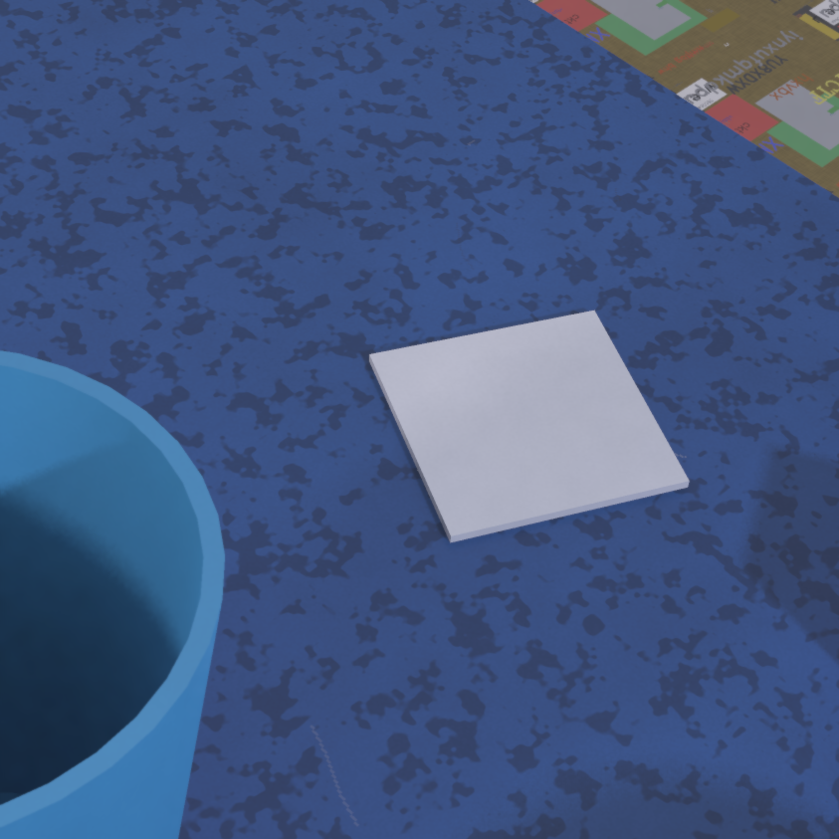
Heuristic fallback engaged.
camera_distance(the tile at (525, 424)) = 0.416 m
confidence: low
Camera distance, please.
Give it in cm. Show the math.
Real size ≈ 5.6 cm
Edges: (408, 449), (640, 394)
Size in pixels = √((640 - 408)² + (449 - 394)²) = 238 px
Focal length ≈ 1960 px
Depth = focal length × real size / size in pixels = 1960 × 5.6 / 238 = 46.1 cm
